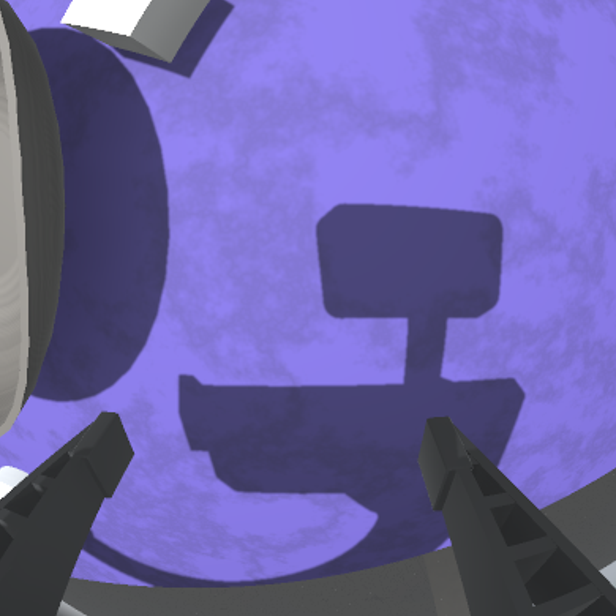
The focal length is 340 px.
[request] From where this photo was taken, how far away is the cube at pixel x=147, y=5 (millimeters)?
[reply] 58 millimetres
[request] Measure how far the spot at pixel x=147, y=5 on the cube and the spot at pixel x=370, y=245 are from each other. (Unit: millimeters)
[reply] 100 millimetres
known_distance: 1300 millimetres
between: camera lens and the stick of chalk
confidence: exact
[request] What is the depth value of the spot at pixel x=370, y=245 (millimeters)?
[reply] 111 millimetres
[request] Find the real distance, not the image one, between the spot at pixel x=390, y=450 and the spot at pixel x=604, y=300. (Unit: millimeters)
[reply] 123 millimetres
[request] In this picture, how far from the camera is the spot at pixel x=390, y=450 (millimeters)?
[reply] 145 millimetres
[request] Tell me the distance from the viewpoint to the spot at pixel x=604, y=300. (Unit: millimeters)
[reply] 115 millimetres
